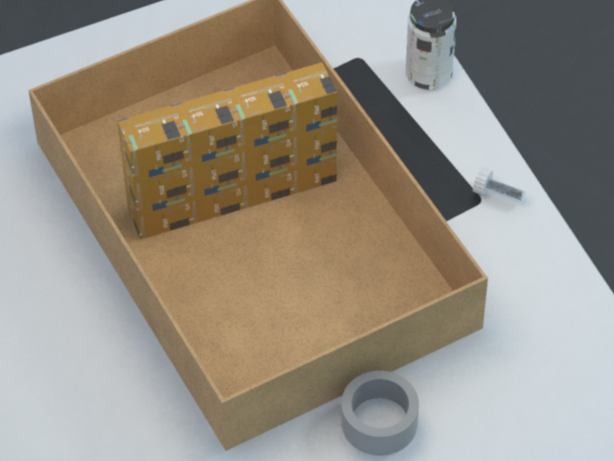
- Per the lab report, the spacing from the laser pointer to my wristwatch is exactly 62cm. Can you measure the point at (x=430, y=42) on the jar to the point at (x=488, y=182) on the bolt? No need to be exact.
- around 23cm
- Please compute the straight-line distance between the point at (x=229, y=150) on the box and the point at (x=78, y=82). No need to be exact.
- around 28cm
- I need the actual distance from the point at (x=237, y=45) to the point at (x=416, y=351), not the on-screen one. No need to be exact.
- around 60cm
